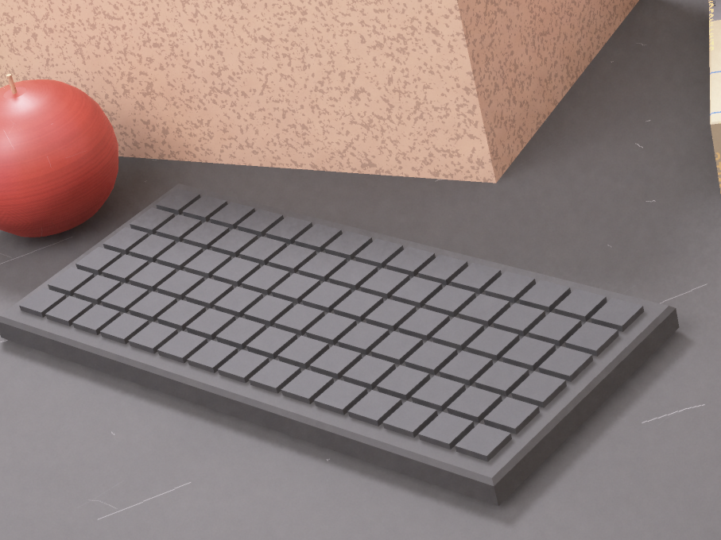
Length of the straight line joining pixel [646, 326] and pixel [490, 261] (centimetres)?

9.6 cm

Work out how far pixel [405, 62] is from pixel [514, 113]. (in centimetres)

6.5 cm

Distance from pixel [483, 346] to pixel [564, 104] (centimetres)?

23.8 cm

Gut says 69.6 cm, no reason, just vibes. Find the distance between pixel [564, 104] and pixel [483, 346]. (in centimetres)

23.8 cm

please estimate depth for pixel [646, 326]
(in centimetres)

90.3 cm

